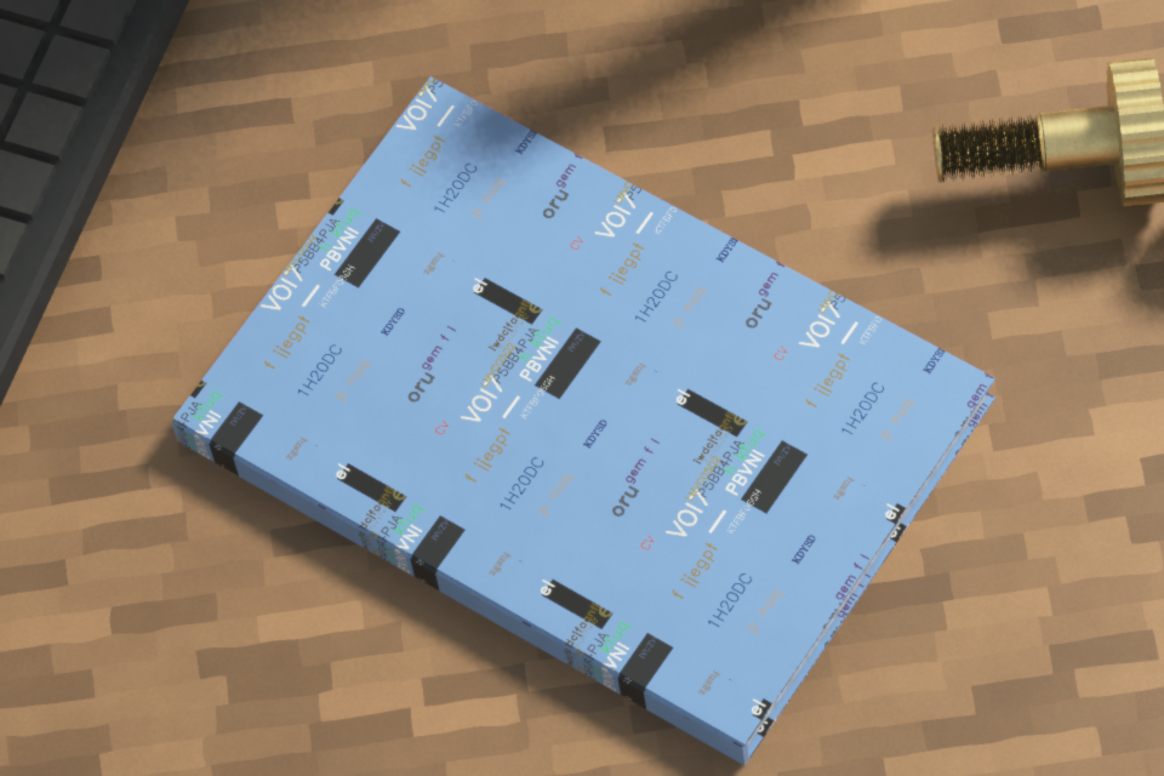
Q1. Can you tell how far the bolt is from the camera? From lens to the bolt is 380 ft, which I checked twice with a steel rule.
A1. That 380 ft doesn't fit this picture. I'd estimate 4.4 ft.

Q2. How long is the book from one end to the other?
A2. 0.6 ft

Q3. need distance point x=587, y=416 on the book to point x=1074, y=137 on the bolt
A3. 0.5 ft

